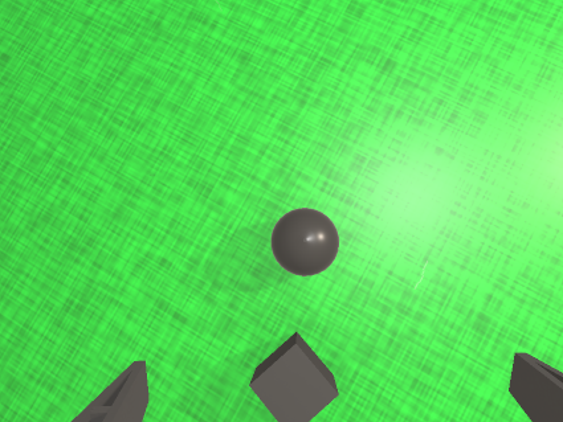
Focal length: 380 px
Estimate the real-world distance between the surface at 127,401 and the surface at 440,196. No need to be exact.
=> 8 inches
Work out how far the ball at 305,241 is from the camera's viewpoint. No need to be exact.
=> 8 inches
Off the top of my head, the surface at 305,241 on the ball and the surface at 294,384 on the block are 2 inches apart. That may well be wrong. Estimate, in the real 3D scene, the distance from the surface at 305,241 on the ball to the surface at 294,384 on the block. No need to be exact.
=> 3 inches
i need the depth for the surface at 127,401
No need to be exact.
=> 3 inches
